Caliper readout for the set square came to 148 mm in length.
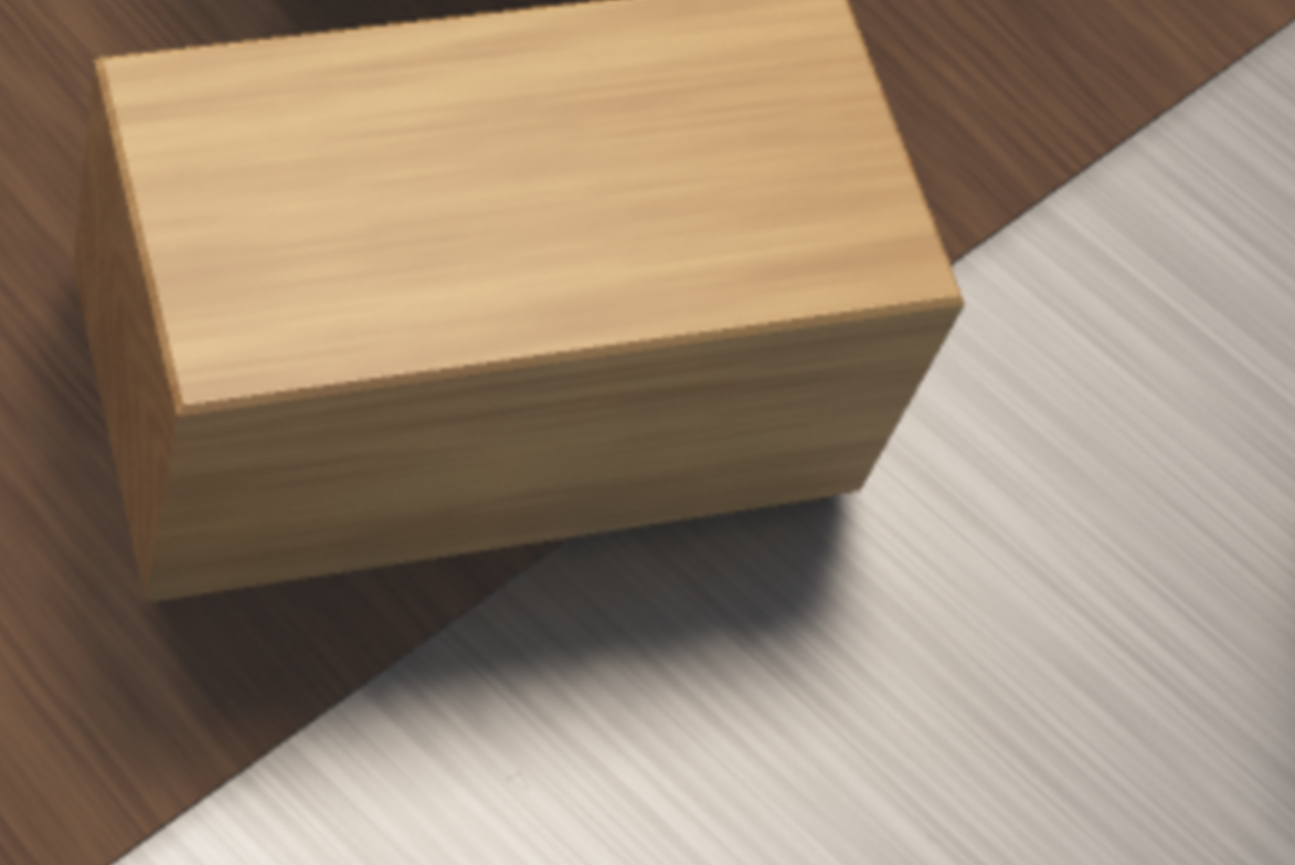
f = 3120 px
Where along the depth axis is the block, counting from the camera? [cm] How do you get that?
True size ~ 9.5 cm
Edge pixels: (87, 336), (925, 207)
Apparent size = sqrt((925 - 87)**2 + (336 - 207)**2) = 848 px
Depth = focal length * true size / apparent size = 3120 * 9.5 / 848 = 35.0 cm
